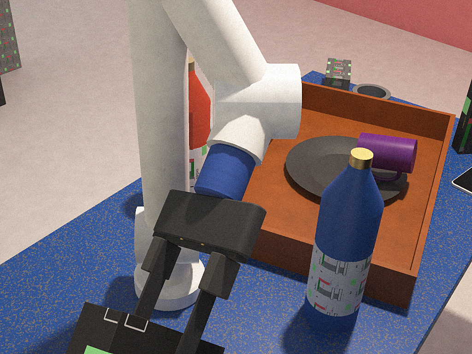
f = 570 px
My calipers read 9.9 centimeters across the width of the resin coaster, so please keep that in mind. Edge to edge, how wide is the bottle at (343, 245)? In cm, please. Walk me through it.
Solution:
Depth ≈ 81.5 cm
Endpoints: (315, 233), (373, 247)
Apparent size = √((373 - 315)² + (247 - 233)²) = 60 px
Physical size = depth × apparent size / focal length = 81.5 × 60 / 570 = 8.6 cm
